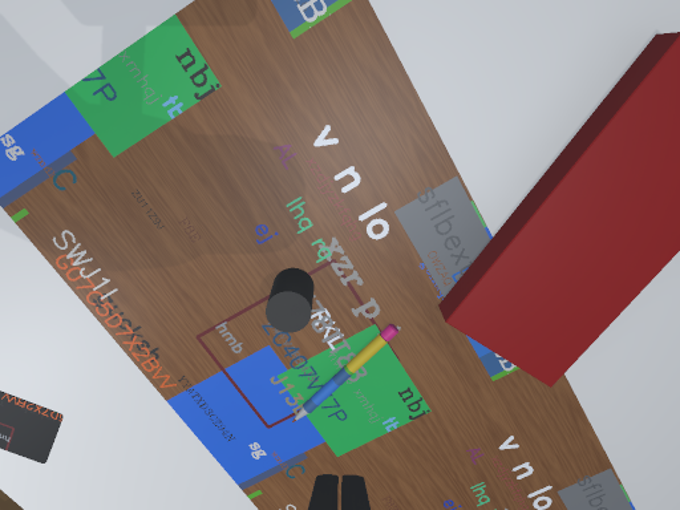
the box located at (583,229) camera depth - 33.1 centimetres
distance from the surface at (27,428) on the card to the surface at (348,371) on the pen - 26.2 centimetres
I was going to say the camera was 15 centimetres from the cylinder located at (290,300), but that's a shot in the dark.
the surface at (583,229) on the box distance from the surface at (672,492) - 27.4 centimetres
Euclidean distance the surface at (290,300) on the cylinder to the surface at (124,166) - 14.1 centimetres
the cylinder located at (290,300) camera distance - 33.2 centimetres
